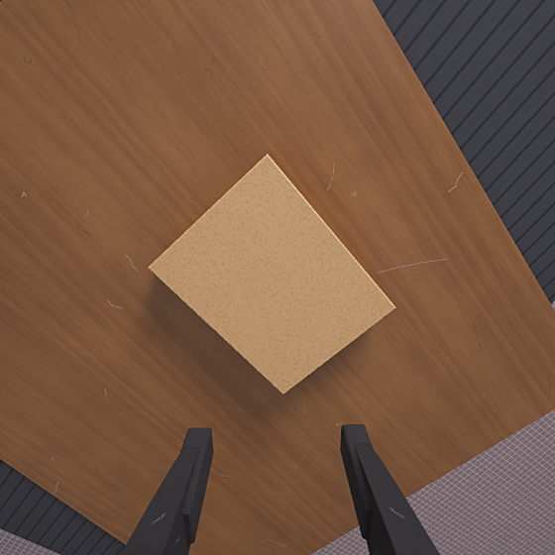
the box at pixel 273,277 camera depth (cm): 17.3
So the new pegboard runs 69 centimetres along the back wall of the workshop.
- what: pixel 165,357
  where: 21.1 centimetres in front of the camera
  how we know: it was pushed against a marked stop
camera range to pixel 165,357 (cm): 21.1
